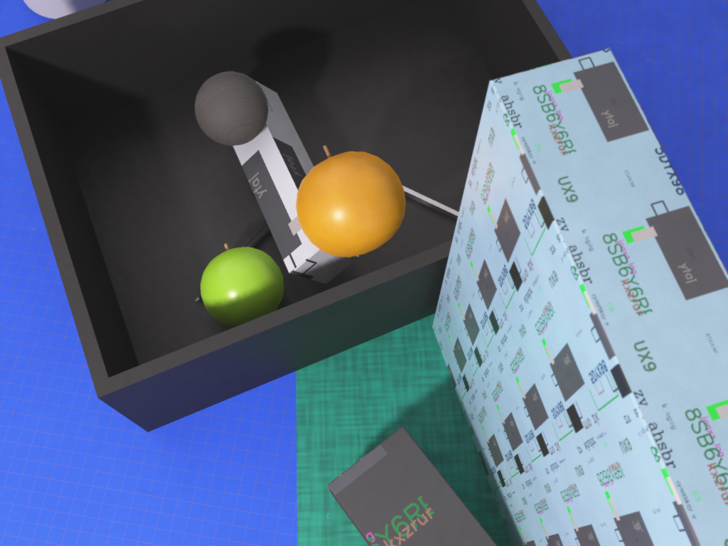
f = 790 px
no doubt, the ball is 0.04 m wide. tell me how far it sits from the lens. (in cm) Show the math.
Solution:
Physical size = 4.0 cm, as given
Endpoints: (195, 108), (267, 108)
Apparent size = 267 - 195 = 72 px
Distance = focal length × physical size / apparent size = 790 × 4.0 / 72 = 43.9 cm
